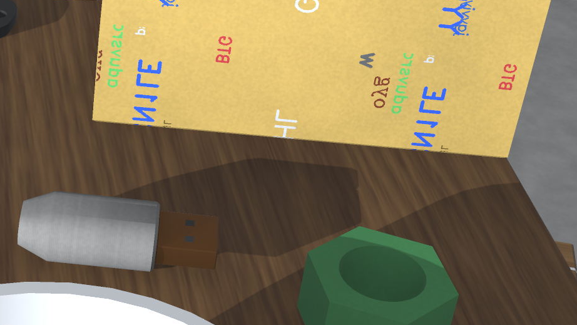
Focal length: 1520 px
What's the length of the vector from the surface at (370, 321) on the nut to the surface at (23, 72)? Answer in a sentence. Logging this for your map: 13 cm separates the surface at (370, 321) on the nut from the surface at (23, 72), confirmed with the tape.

Measured in 3D, the distance from the surface at (370, 321) on the nut to the surface at (23, 72) is 13 cm.

